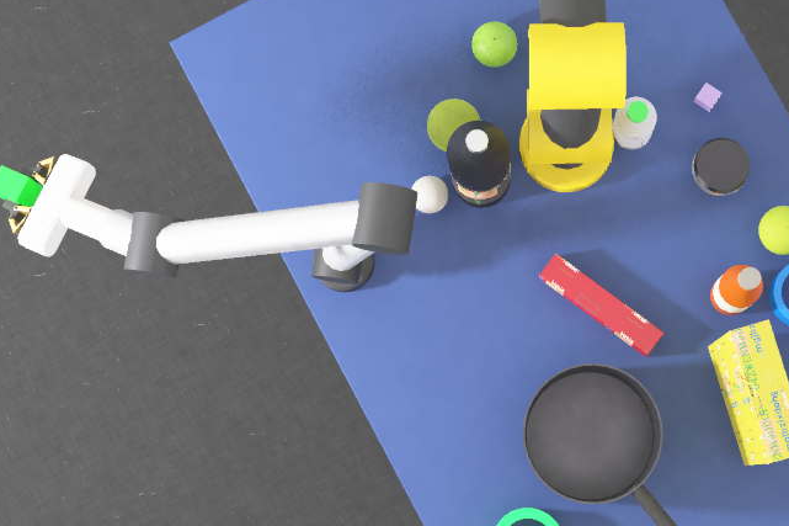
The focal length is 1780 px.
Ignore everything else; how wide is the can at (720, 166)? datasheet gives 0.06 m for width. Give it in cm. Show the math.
Real size ~ 6.0 cm, as given
There's nothing to calculate: the width is 6.0 cm.
